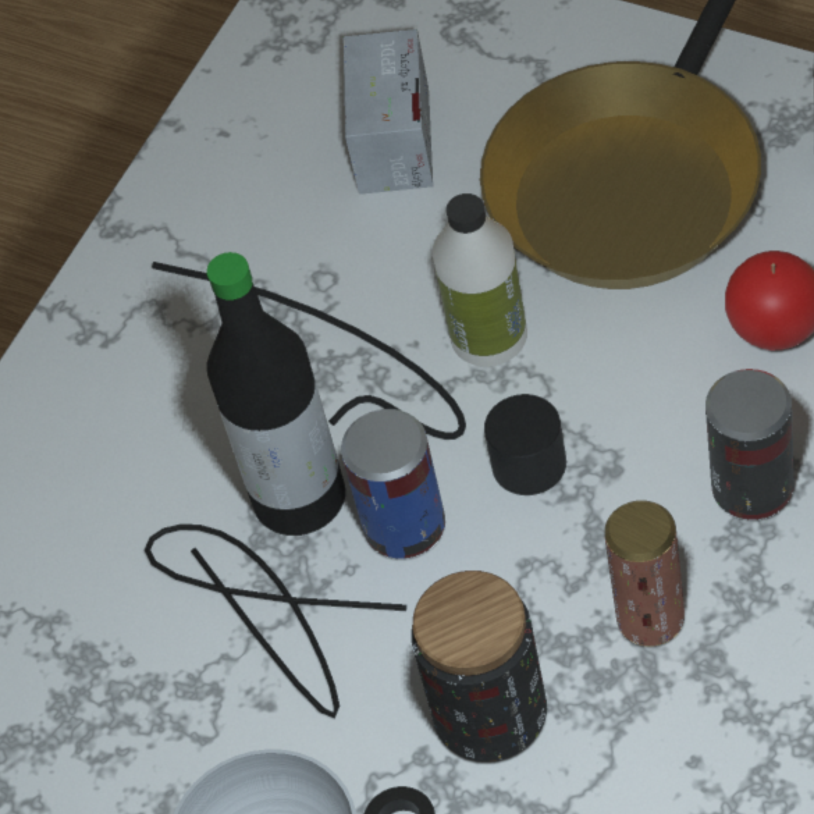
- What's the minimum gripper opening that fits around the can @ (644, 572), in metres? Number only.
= 0.05
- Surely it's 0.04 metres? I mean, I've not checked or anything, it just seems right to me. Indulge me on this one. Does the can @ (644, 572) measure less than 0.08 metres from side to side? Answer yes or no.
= Yes.
